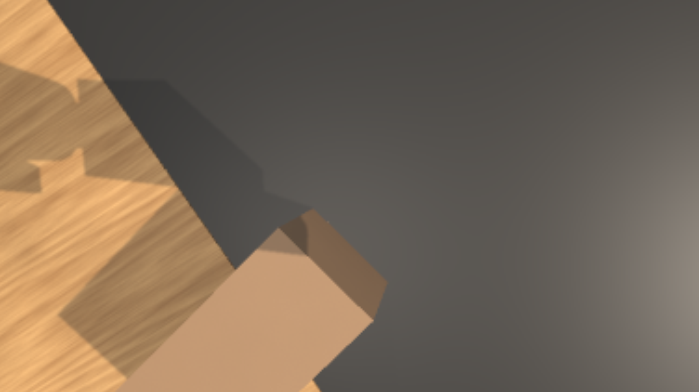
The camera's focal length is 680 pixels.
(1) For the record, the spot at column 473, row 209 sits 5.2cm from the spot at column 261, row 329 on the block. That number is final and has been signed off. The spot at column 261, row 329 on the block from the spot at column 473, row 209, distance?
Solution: It comes to 5.2cm.
